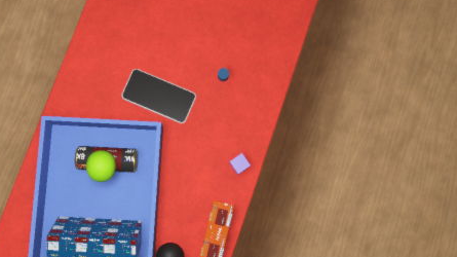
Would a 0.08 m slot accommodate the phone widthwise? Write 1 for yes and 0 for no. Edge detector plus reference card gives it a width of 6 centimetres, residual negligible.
1
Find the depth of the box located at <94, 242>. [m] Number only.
1.24
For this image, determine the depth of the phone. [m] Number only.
1.37
